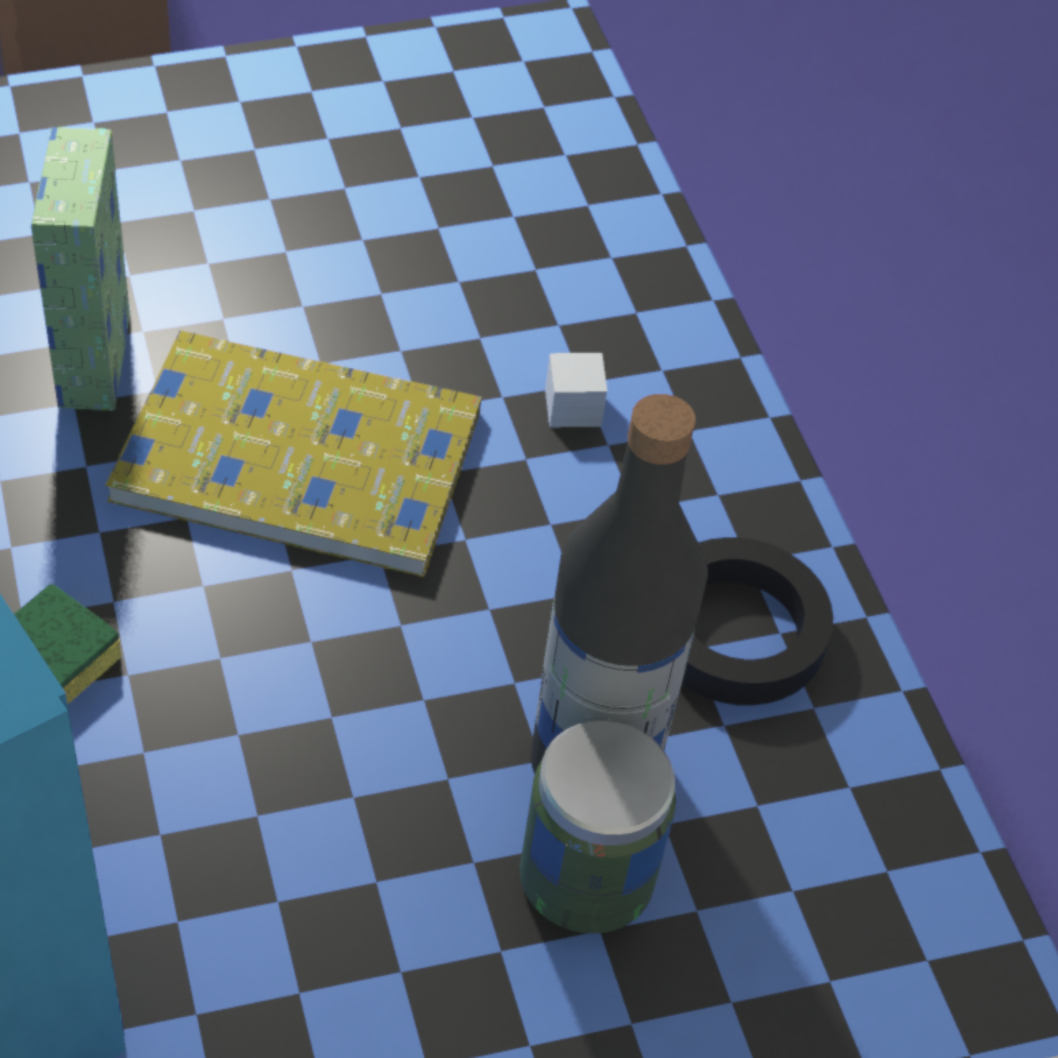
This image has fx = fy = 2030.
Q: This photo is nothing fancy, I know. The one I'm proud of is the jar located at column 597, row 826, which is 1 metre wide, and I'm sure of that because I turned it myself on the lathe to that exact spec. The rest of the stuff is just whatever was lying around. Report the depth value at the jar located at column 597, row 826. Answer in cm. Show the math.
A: 1 metre can't be right, so I'll go by the picture.
Real size ≈ 7.3 cm
Endpoints: (528, 815), (667, 838)
Size in pixels = sqrt((667 - 528)^2 + (838 - 815)^2) = 141 px
Distance = focal length * real size / size in pixels = 2030 * 7.3 / 141 = 105.1 cm
